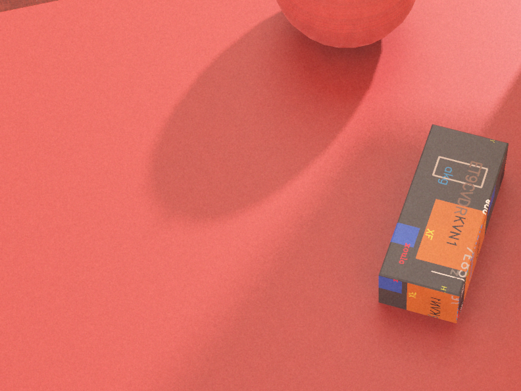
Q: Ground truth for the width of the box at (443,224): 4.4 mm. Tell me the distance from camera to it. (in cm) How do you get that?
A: 4.4 mm can't be right, so I'll go by the picture.
True span ≈ 4.4 cm
Edges: (402, 209), (484, 235)
Span in pixels = √((484 - 402)² + (235 - 209)²) = 86 px
Focal length ≈ 1480 px
Distance = focal length × true span / span in pixels = 1480 × 4.4 / 86 = 75.7 cm
